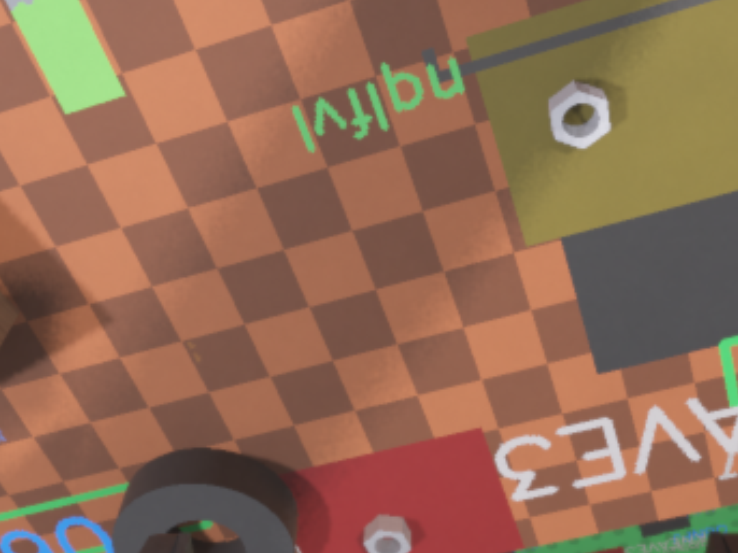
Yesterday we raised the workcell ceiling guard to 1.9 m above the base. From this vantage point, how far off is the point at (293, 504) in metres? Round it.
~0.38 m
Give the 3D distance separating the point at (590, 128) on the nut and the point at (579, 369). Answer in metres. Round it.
~0.09 m
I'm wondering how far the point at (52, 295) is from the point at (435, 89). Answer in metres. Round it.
~0.15 m
